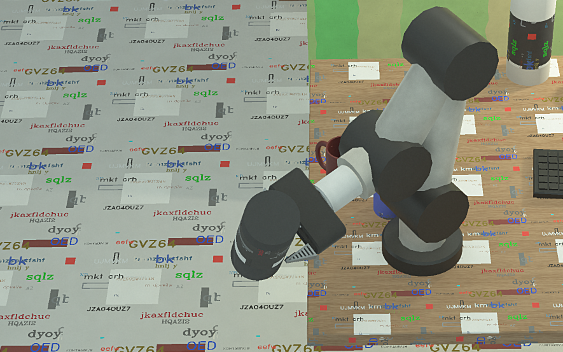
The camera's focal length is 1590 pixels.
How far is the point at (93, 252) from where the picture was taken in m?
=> 3.81 m
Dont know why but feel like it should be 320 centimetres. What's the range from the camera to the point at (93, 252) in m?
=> 3.81 m
